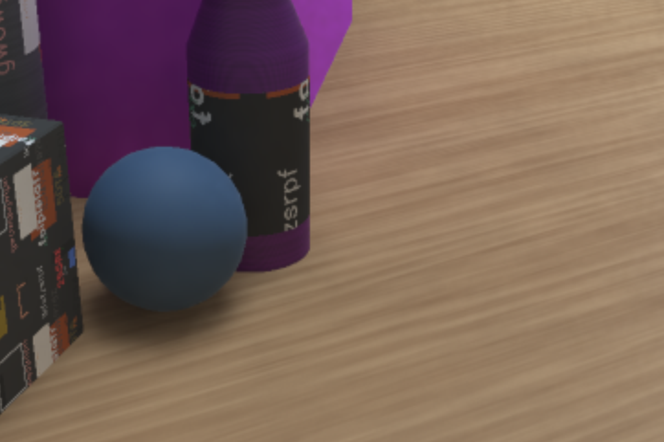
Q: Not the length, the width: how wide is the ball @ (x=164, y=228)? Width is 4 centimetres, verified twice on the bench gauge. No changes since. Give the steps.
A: Physical span = 4.0 cm (given)
So the width is 4.0 cm.
